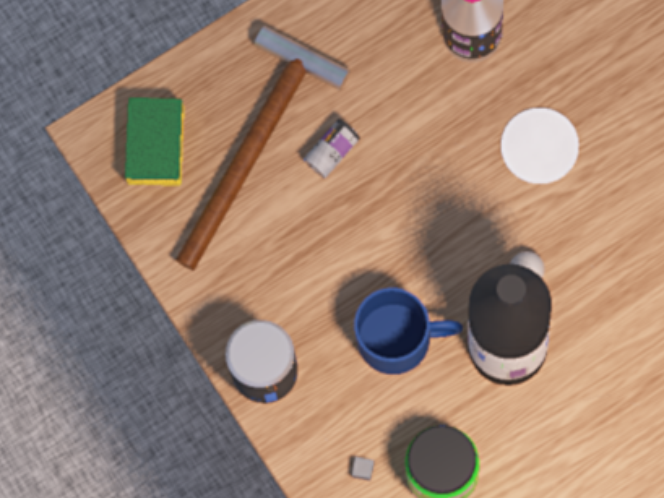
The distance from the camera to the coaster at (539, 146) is 4.2 m.
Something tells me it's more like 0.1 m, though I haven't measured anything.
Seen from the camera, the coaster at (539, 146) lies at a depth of 4.2 m.
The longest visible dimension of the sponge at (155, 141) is 0.1 m.
